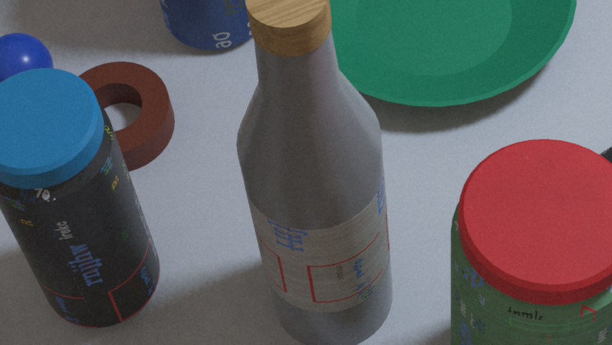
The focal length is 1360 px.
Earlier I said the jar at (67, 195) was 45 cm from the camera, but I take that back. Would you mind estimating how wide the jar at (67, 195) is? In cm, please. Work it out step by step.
Distance from the camera ~ 60.5 cm
Edges: (10, 227), (127, 168)
Span in the image = sqrt((127 - 10)**2 + (227 - 168)**2) = 131 px
True span = distance from the camera * span in the image / focal length = 60.5 * 131 / 1360 = 5.8 cm
